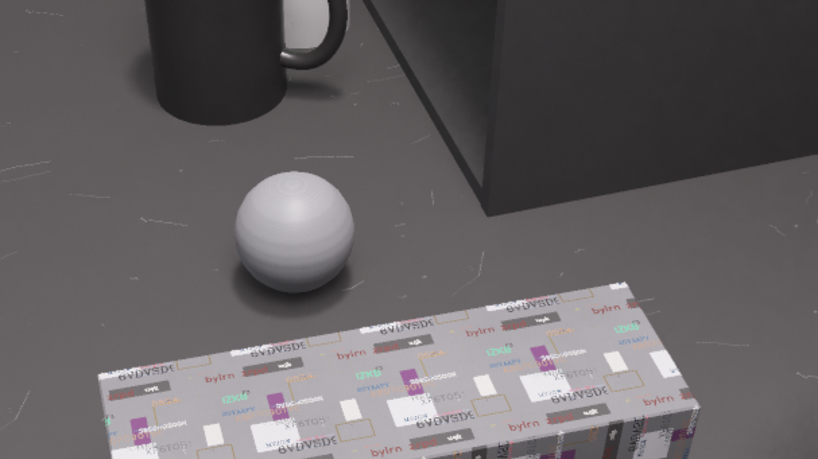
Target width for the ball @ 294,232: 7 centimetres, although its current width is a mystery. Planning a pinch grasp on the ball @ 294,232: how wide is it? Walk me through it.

Depth ≈ 62.3 cm
Edge pixels: (235, 232), (353, 232)
Size in the image = 353 - 235 = 118 px
Focal length ≈ 1350 px
Actual size = depth × size in the image / focal length = 62.3 × 118 / 1350 = 5.4 cm
